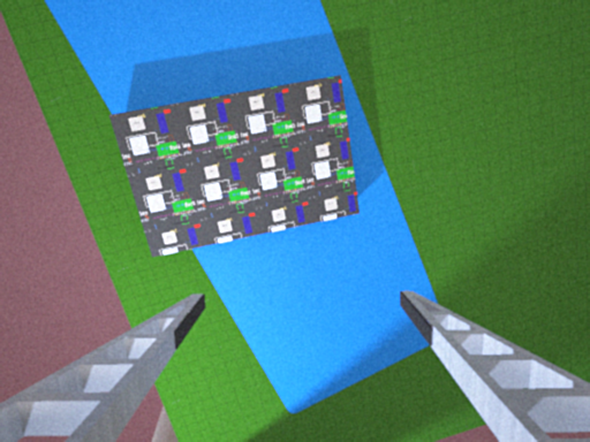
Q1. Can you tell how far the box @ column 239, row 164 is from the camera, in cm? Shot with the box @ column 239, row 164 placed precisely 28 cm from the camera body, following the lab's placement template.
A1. 28

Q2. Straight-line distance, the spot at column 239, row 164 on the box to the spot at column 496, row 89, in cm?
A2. 26.5

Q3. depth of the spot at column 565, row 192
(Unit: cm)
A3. 36.9

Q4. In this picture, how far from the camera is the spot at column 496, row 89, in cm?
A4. 33.2

